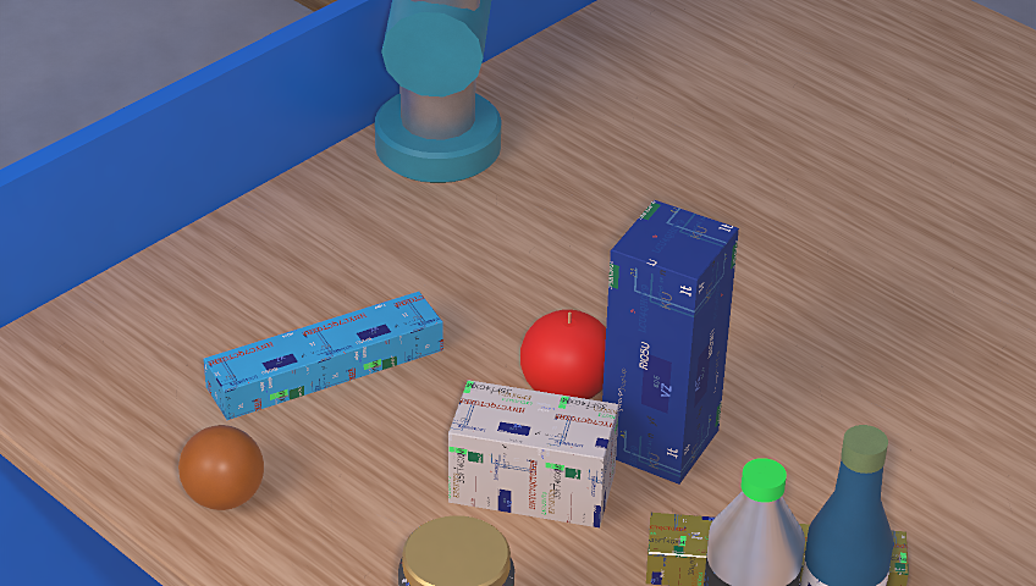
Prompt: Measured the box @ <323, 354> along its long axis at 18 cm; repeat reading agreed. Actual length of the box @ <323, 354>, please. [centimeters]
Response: 18

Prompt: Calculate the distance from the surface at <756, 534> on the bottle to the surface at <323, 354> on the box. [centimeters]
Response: 43

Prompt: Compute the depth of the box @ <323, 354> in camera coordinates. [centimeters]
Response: 167

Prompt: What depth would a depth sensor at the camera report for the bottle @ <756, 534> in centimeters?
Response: 138

